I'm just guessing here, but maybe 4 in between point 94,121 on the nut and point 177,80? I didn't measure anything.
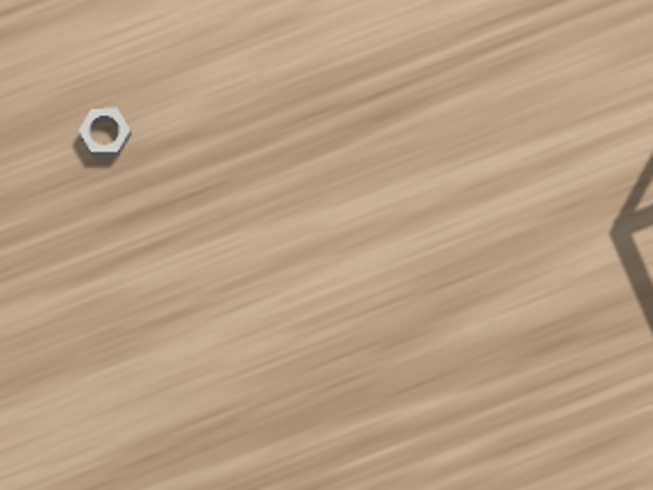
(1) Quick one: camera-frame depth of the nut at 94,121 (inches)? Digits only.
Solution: 26
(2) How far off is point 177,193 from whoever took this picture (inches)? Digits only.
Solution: 26
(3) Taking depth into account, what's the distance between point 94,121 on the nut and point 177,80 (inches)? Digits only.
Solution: 1
